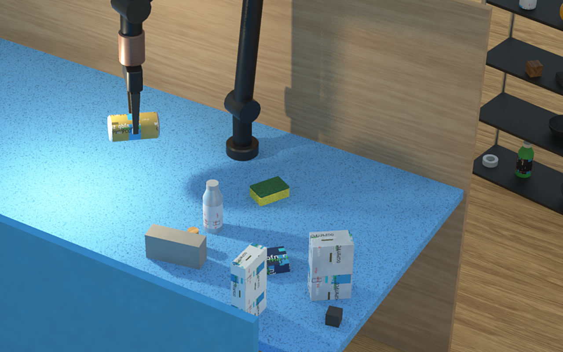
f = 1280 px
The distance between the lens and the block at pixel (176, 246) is 3.02 metres.
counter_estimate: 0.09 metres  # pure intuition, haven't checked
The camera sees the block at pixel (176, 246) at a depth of 3.02 metres.
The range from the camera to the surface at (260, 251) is 2.82 metres.
